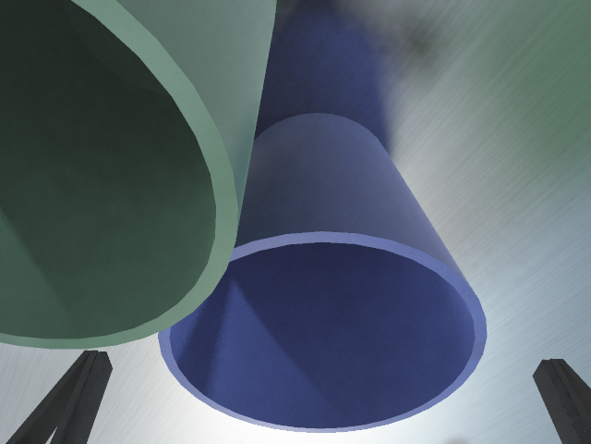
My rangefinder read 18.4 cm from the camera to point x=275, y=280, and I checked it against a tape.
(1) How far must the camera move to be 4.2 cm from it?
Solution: 14.2 cm
